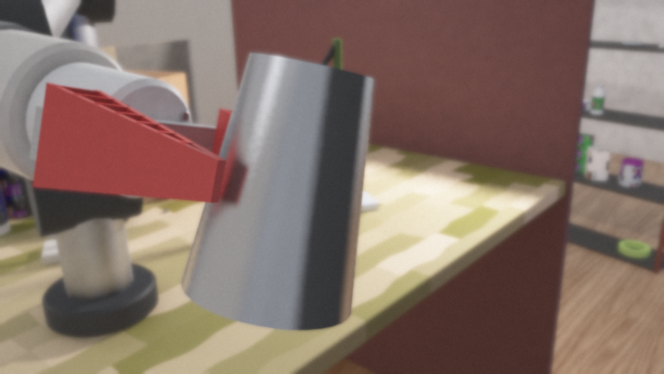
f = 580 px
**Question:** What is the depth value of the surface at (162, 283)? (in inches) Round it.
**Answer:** 32

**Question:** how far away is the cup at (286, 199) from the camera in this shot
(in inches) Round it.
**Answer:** 8

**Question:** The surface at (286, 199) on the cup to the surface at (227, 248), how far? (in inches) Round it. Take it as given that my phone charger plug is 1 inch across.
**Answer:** 1

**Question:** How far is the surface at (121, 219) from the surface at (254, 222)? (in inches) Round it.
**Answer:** 22

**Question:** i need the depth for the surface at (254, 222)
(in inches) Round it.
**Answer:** 8

